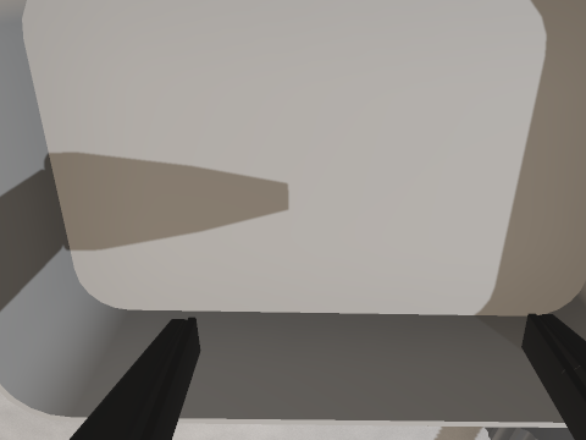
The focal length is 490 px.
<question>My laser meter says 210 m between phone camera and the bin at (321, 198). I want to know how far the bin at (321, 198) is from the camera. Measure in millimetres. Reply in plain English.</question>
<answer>210 m can't be right. It looks like about 210 millimeters.</answer>
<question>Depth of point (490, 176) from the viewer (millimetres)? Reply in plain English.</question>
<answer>203 millimeters.</answer>
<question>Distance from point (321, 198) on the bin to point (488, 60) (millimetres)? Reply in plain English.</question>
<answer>85 millimeters</answer>
